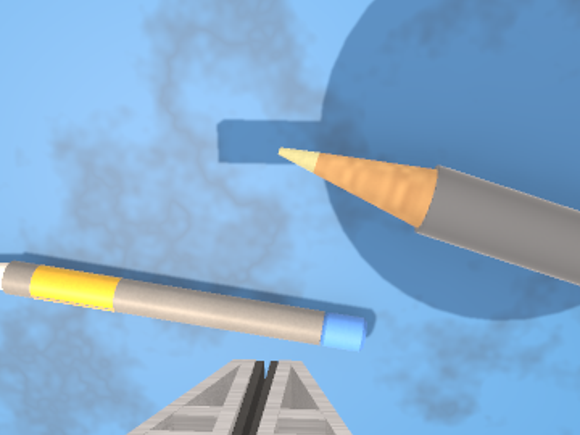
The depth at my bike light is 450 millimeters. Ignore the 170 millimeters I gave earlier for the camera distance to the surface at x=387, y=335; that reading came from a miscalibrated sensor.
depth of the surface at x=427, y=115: 149 millimeters.
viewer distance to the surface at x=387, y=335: 167 millimeters.
